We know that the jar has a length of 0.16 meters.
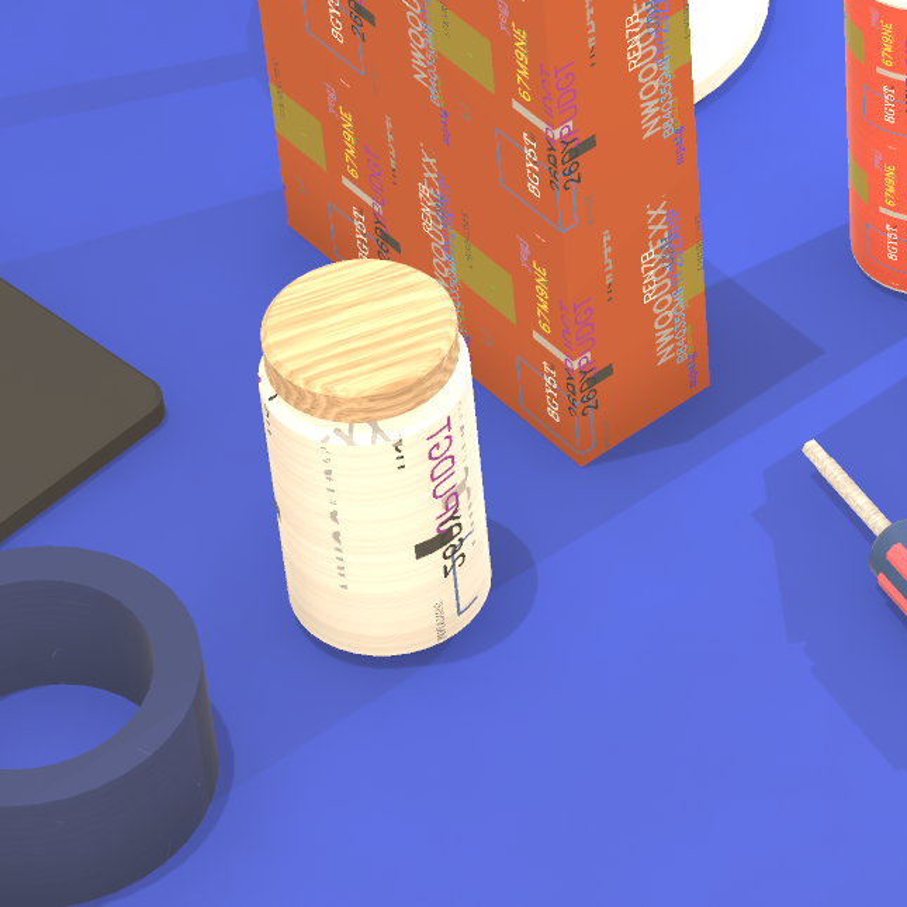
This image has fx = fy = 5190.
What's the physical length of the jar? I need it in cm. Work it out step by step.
Physical size ≈ 16.0 cm (as stated)
Answer: 16.0 cm
